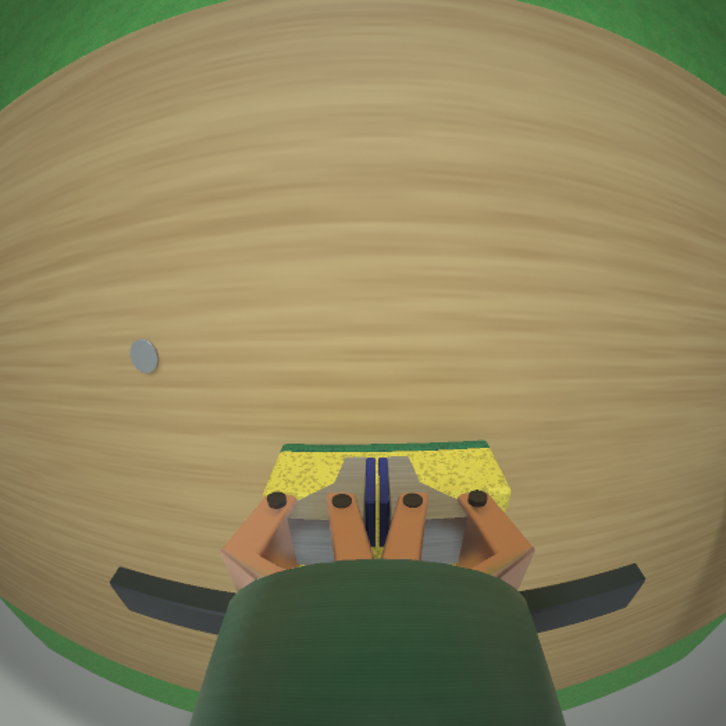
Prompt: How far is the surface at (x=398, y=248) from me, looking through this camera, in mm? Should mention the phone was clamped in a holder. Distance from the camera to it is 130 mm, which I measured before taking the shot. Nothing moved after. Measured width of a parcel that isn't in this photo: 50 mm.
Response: Depth: 130 mm.

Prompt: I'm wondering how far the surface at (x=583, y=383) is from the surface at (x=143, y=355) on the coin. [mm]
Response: Straight line: 209 mm.

